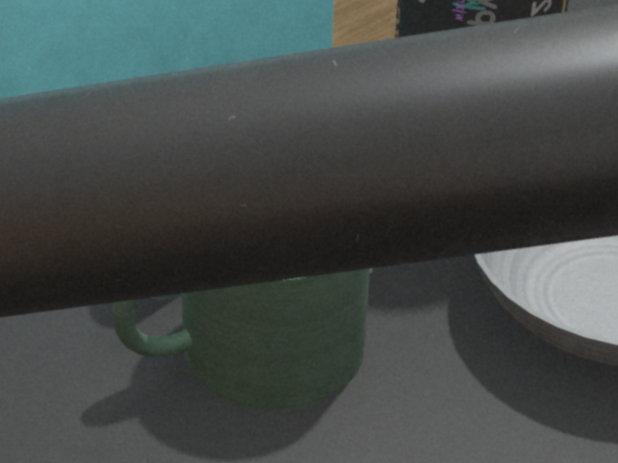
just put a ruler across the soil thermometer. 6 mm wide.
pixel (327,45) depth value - 1291 mm
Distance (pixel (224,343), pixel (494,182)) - 311 mm
